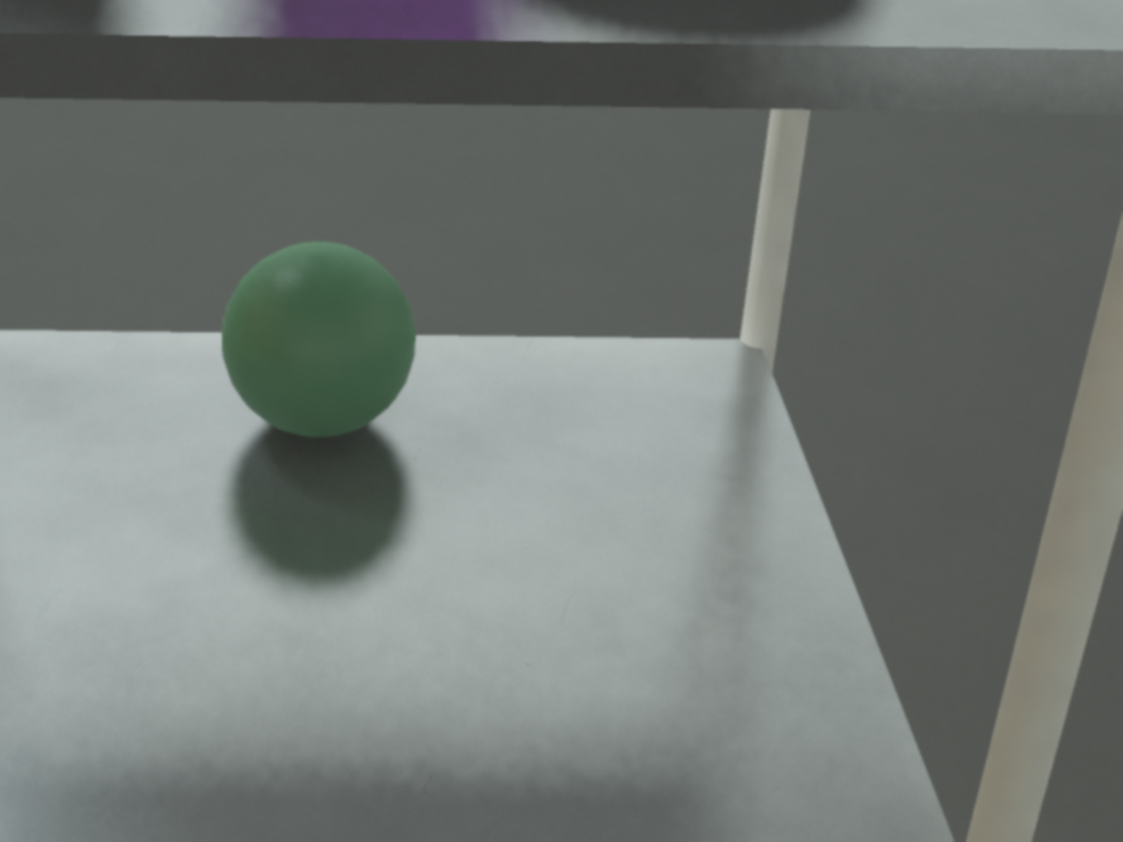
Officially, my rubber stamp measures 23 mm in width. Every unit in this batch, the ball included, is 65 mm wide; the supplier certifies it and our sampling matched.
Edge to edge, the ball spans 65 mm.
